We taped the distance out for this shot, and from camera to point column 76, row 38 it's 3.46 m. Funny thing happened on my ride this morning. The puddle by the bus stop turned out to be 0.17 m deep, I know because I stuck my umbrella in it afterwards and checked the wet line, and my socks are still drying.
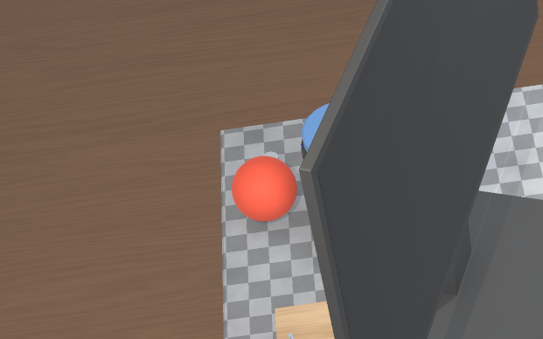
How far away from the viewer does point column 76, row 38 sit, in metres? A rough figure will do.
3.46

